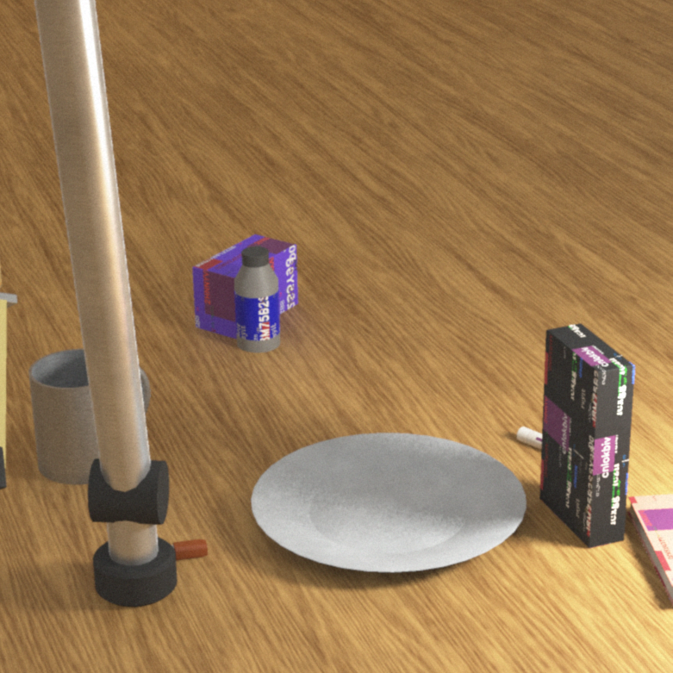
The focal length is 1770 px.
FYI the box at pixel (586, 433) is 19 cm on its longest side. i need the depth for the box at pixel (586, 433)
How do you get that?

Real span ≈ 19.0 cm (from the question)
Endpoints: (583, 541), (591, 331)
Span in the image = sqrt((591 - 583)^2 + (541 - 331)^2) = 210 px
Depth = focal length * real span / span in the image = 1770 * 19.0 / 210 = 160.1 cm
